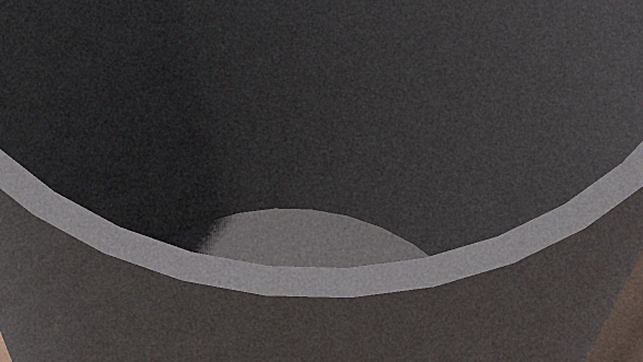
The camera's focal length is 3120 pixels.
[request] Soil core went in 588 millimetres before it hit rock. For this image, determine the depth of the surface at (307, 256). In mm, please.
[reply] about 399 millimetres
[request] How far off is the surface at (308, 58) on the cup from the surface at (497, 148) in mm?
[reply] about 25 millimetres
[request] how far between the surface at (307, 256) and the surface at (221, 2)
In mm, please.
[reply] about 45 millimetres
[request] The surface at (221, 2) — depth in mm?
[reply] about 368 millimetres
